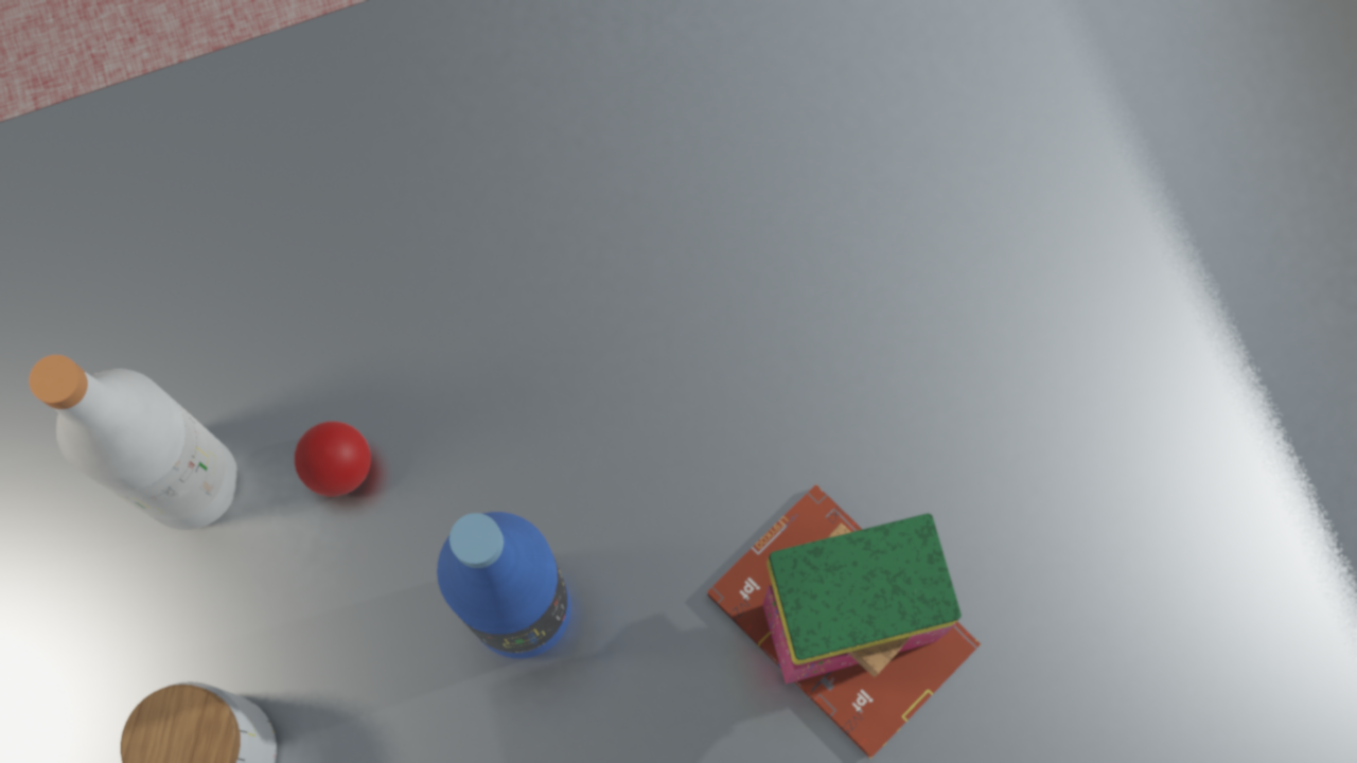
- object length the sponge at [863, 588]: 11.4cm
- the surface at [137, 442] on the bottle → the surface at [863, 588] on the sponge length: 48.4cm
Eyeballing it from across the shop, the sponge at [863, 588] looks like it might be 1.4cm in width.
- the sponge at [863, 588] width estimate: 7.5cm
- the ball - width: 5.6cm
